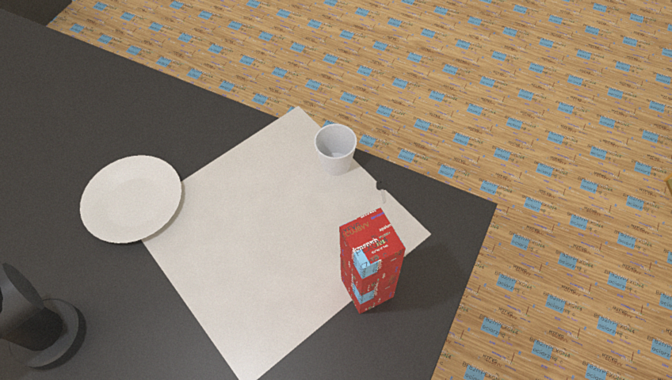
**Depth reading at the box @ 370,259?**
68.2 cm

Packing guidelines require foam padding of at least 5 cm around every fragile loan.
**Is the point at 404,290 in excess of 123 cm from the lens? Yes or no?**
No

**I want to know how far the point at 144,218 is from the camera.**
96.1 cm

